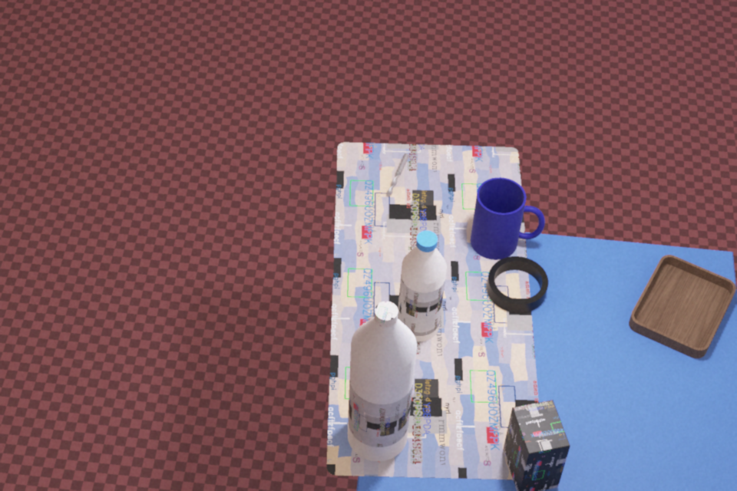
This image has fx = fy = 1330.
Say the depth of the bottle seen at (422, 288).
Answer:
1.96 m
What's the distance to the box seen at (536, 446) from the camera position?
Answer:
1.82 m
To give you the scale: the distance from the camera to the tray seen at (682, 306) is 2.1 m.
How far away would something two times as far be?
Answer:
4.2 m
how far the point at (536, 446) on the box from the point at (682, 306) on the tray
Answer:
0.44 m
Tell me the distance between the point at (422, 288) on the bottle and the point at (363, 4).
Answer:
2.13 m
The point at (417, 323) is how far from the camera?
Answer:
2.01 m
